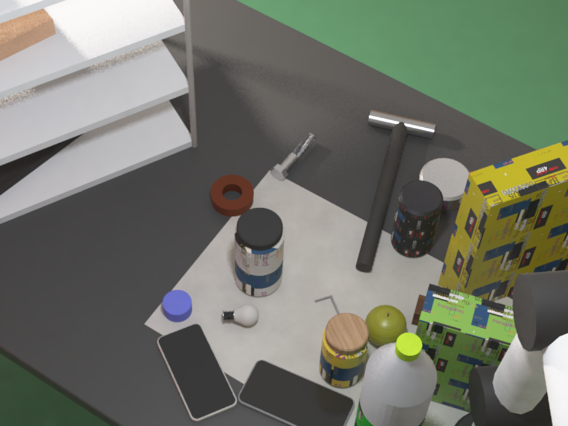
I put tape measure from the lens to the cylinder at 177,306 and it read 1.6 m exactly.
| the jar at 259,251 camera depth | 1.5 m |
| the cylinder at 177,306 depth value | 1.6 m |
